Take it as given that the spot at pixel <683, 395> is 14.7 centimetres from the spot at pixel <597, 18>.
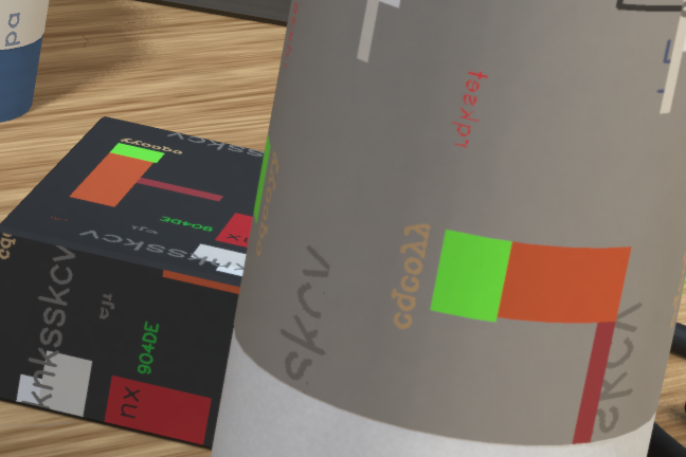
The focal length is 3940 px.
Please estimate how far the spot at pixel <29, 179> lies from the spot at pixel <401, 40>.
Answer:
18.3 centimetres
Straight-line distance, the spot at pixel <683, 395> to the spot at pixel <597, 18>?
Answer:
14.7 centimetres
